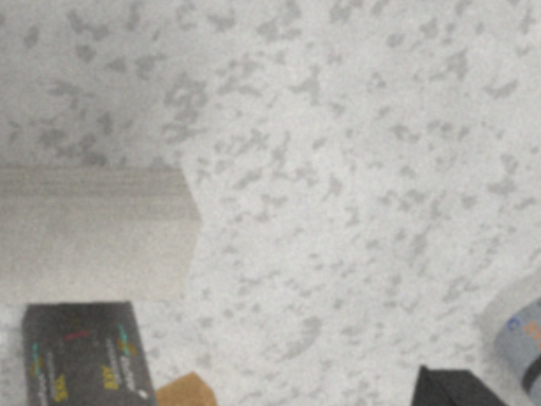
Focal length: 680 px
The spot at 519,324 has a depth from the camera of 380 mm.
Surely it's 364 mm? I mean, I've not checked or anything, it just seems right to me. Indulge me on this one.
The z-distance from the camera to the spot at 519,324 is 380 mm.
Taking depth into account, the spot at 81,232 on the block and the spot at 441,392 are 151 mm apart.
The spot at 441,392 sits 113 mm from the camera.
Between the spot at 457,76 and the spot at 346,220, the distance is 74 mm.
